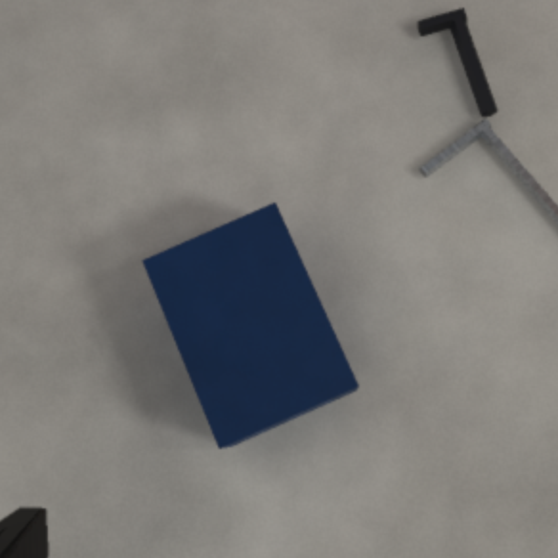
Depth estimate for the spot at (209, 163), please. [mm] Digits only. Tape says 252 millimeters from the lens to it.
252
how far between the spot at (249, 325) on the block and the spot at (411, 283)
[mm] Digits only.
59
